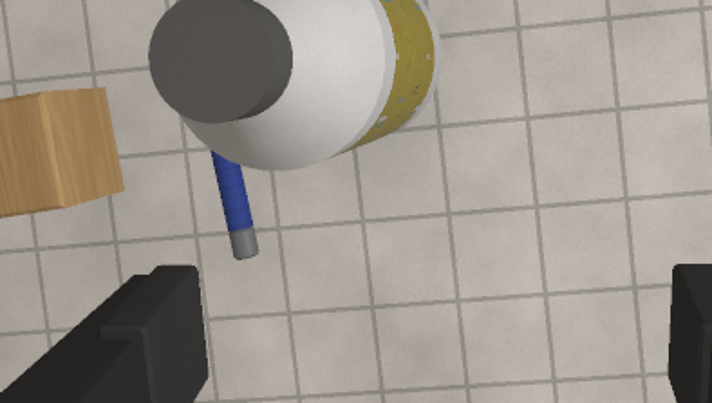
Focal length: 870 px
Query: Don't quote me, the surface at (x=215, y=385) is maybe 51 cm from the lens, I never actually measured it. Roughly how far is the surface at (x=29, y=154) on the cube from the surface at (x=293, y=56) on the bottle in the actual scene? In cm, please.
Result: 14 cm
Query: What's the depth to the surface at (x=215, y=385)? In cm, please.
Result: 37 cm
